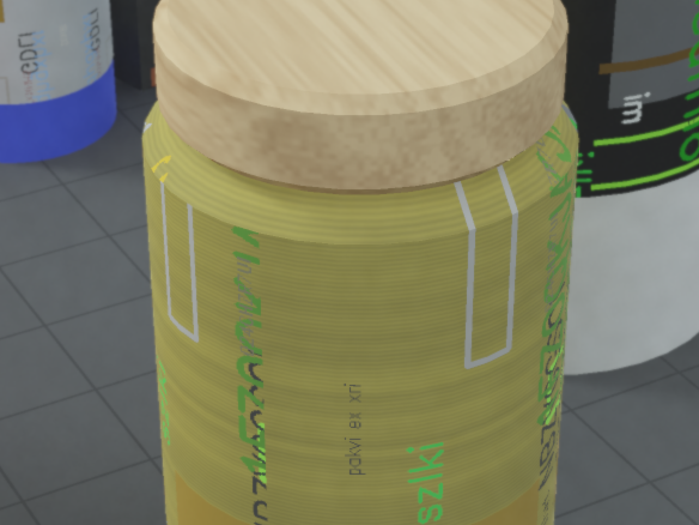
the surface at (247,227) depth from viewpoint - 0.287 m
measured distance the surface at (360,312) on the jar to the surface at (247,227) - 0.019 m
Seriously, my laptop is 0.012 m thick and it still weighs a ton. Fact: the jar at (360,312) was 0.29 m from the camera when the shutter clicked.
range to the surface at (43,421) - 0.406 m
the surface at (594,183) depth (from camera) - 0.396 m
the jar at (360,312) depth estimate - 0.29 m
